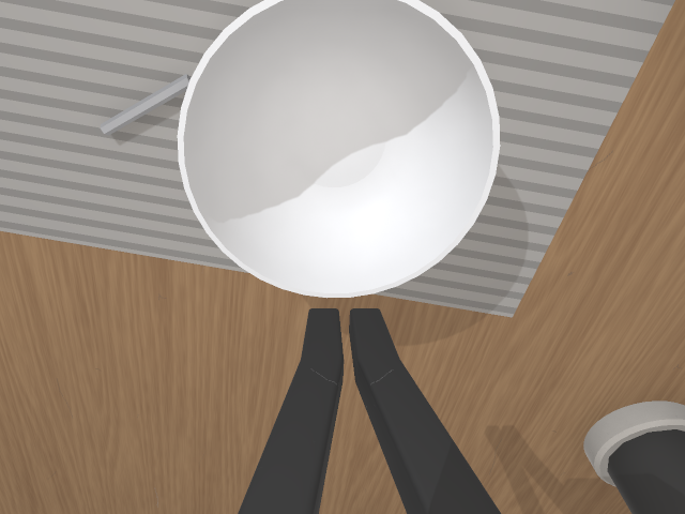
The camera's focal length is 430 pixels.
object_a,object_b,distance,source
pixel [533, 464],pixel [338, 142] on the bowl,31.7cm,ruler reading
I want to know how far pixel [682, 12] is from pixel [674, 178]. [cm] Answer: approximately 8.3cm
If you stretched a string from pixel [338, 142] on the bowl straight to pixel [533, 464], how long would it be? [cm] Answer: 31.7cm
